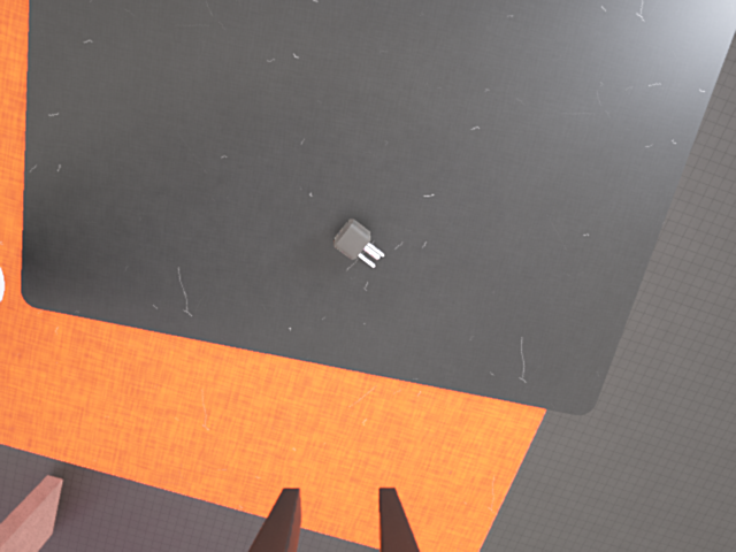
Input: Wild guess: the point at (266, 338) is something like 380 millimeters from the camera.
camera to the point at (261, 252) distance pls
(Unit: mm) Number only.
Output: 461
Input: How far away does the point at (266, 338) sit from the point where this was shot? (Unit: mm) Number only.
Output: 484
